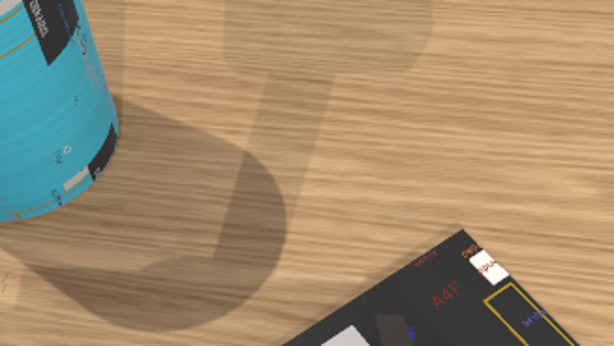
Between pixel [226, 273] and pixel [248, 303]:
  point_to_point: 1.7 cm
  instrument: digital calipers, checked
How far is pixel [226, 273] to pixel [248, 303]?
1.7 cm
